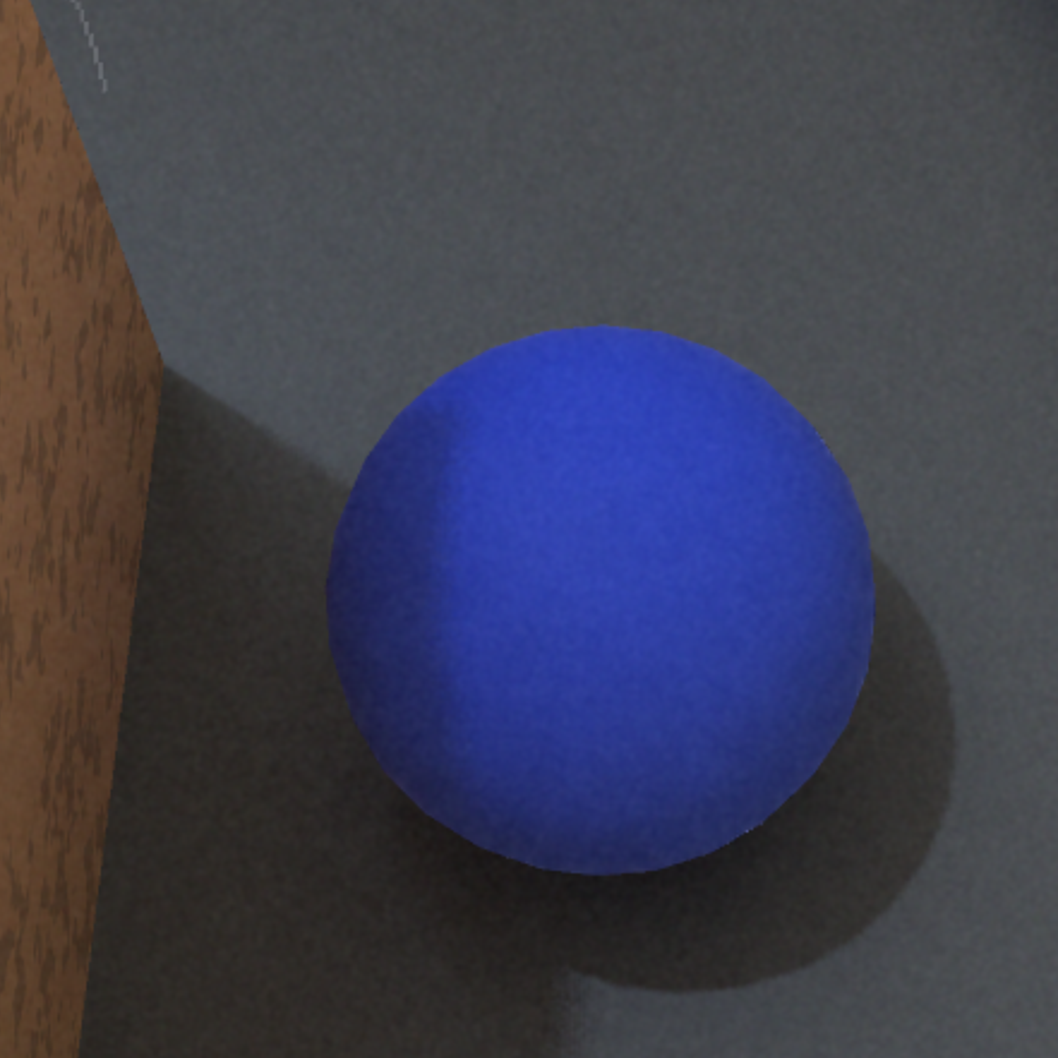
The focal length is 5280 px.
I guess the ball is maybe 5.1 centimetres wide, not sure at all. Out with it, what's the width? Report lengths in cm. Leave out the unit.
4.3

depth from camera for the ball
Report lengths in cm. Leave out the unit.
40.2

